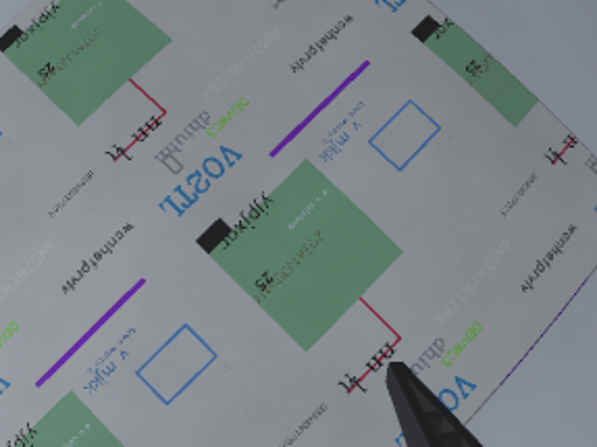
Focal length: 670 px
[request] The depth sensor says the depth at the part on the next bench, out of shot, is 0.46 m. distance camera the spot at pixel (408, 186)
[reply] Somewhere near 0.187 m.
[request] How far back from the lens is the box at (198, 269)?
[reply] 0.178 m or so.
